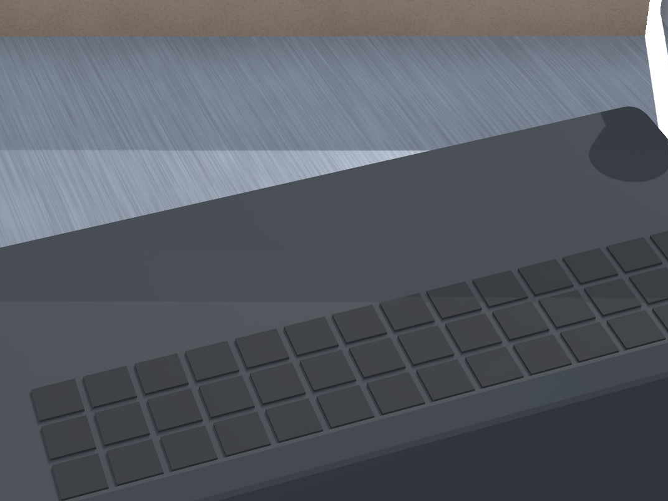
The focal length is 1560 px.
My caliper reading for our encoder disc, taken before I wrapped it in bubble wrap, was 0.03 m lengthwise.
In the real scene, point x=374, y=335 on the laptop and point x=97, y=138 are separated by 0.19 m, point to point.
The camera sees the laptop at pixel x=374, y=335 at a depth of 0.58 m.
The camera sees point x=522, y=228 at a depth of 0.62 m.
